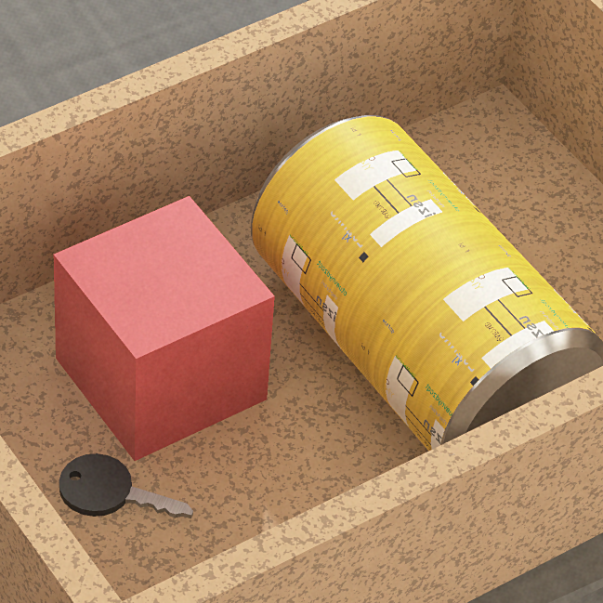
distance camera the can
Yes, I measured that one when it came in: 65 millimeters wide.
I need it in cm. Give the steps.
Physical size ~ 6.5 cm (as stated)
Opposite edges: (341, 349), (488, 221)
Apparent size = sqrt((488 - 341)**2 + (349 - 221)**2) = 195 px
Focal length ~ 2670 px
Distance from the camera = focal length * physical size / apparent size = 2670 * 6.5 / 195 = 89.0 cm
